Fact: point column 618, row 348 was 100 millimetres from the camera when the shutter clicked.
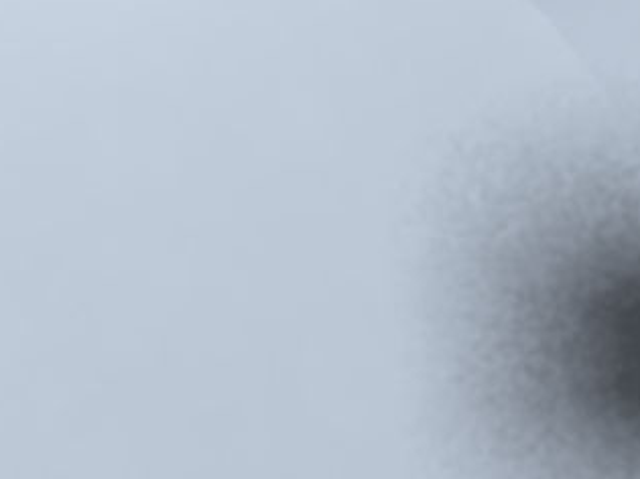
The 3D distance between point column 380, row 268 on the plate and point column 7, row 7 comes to 45 millimetres.
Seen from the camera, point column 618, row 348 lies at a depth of 100 millimetres.
